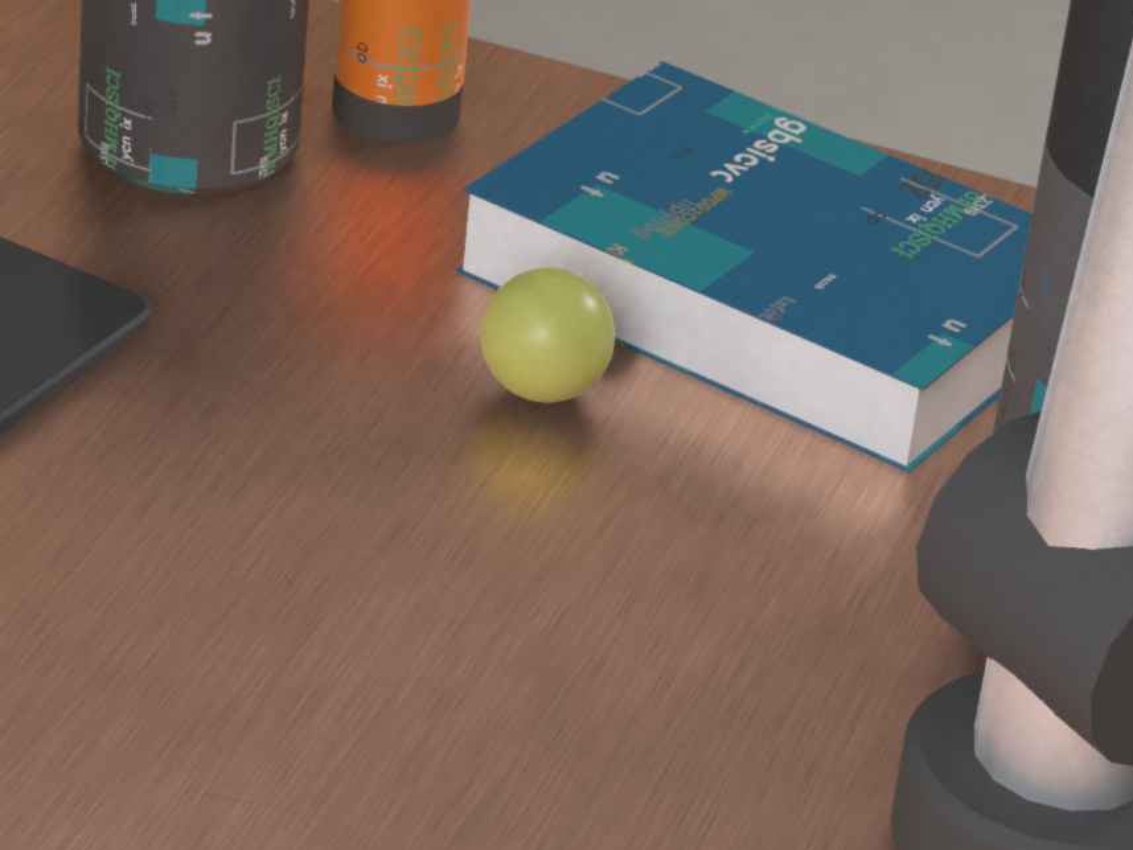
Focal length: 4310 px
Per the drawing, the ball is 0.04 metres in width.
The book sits 1.34 metres from the camera.
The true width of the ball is 0.04 metres.
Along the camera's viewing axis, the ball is 1.29 metres out.
